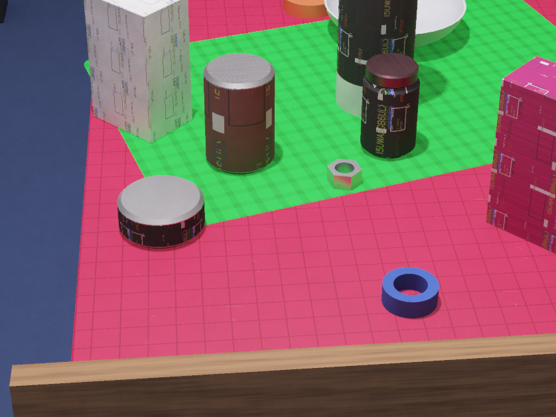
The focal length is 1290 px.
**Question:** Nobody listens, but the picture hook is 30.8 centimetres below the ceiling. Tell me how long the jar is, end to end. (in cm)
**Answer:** 11.3 centimetres

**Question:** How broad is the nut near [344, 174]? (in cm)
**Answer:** 3.5 centimetres

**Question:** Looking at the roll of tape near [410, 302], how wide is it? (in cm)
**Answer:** 5.1 centimetres

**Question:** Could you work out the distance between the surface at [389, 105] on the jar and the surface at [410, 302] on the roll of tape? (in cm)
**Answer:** 27 centimetres

